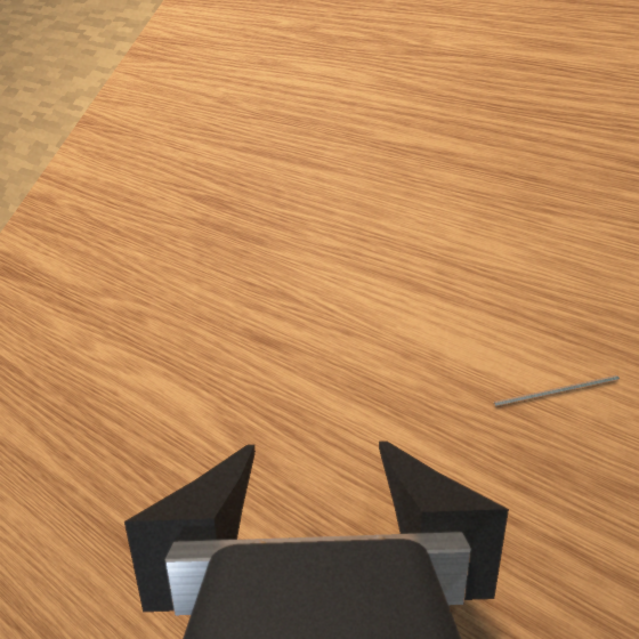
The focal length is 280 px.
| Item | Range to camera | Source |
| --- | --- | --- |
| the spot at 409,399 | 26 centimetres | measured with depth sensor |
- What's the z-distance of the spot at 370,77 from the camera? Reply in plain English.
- It's 36.2 centimetres away.
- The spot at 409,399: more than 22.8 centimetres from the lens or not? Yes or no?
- yes
